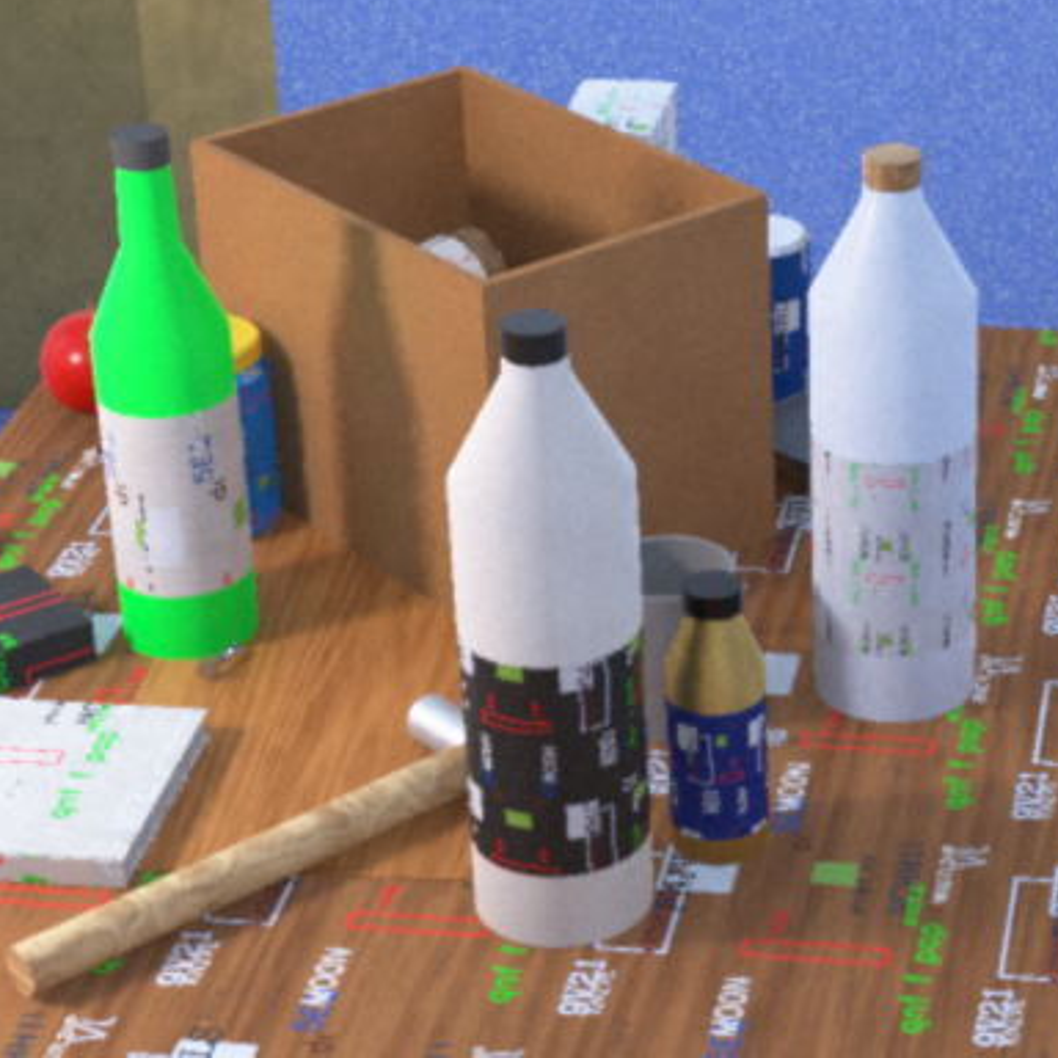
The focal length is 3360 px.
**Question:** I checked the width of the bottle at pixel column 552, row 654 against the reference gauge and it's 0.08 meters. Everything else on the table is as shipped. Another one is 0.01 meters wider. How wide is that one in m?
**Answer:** 0.09

